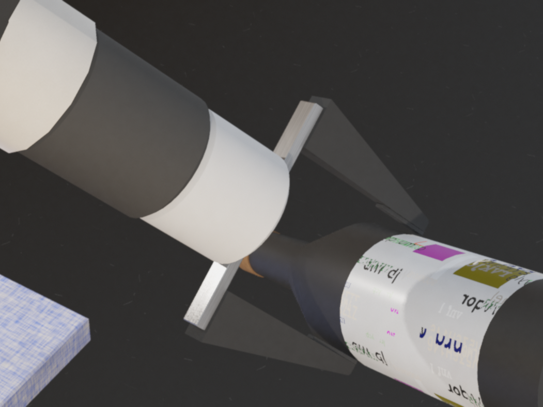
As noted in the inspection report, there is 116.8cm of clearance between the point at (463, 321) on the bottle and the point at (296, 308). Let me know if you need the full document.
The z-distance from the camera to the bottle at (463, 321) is 45.5cm.
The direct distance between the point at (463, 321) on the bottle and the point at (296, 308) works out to 116.8cm.
